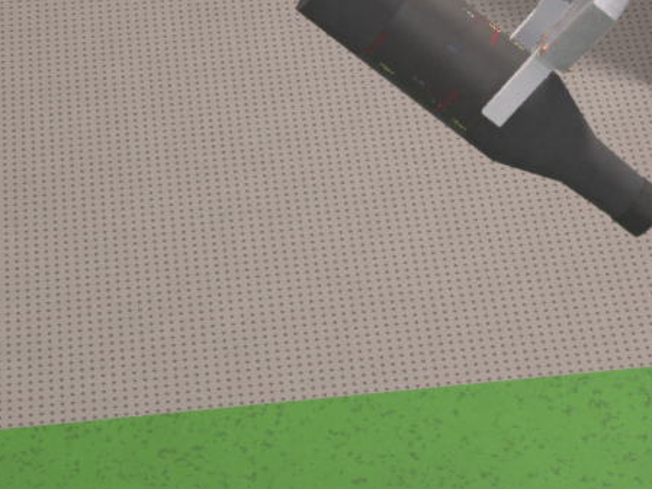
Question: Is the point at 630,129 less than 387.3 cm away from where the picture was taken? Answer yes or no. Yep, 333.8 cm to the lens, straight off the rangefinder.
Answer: Yes

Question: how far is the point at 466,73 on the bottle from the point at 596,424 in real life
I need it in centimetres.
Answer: 43.2 cm

